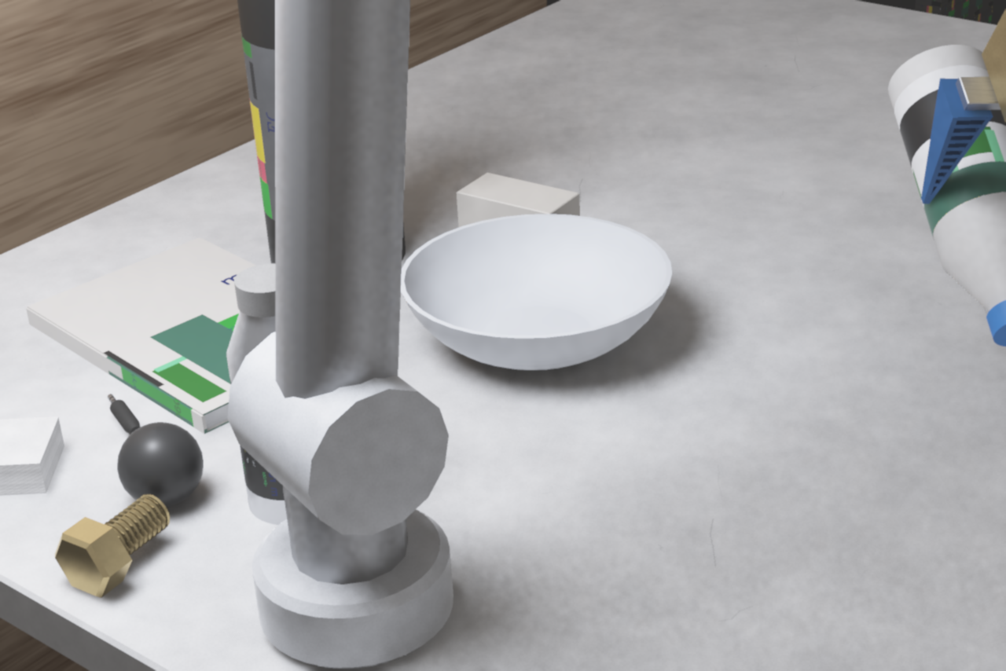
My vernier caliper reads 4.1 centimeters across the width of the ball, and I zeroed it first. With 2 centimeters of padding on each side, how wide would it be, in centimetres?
8.1
